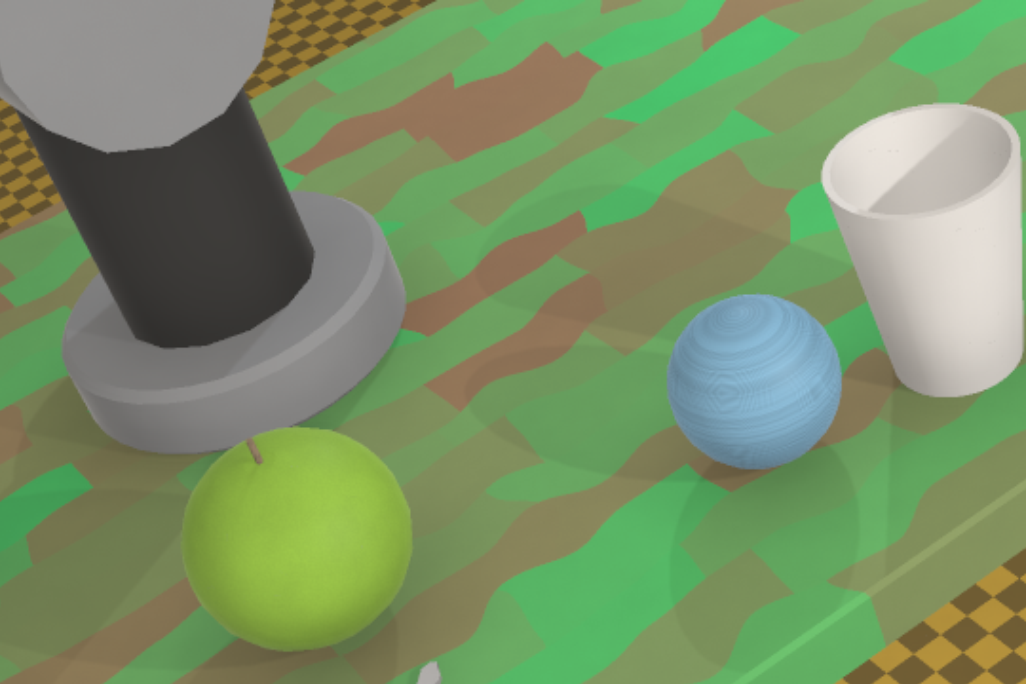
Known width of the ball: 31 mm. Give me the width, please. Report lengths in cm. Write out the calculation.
Actual size ≈ 3.1 cm (as stated)
There's nothing to calculate: the width is 3.1 cm.
